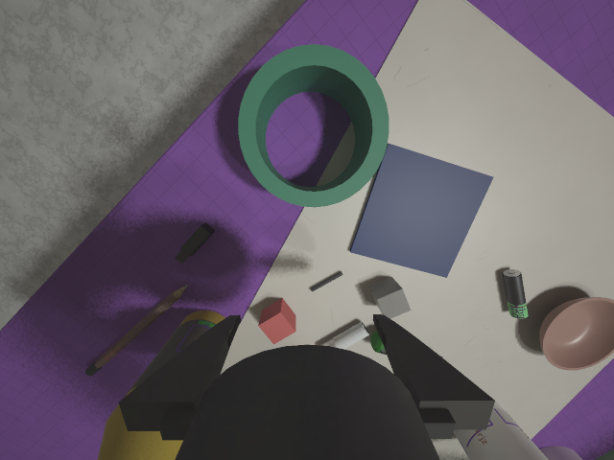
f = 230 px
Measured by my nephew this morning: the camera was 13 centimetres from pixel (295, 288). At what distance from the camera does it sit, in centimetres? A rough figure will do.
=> 13 centimetres
